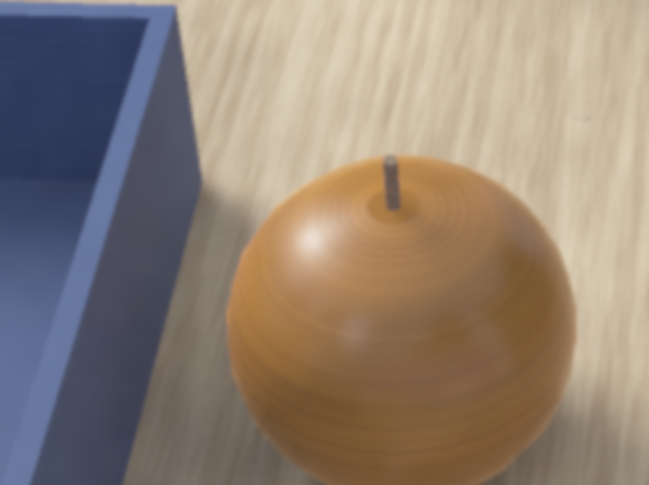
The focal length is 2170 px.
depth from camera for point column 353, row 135 around 0.463 metres
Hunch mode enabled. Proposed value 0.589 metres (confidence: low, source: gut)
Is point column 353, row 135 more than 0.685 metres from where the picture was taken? no
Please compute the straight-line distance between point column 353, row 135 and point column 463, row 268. around 0.114 metres
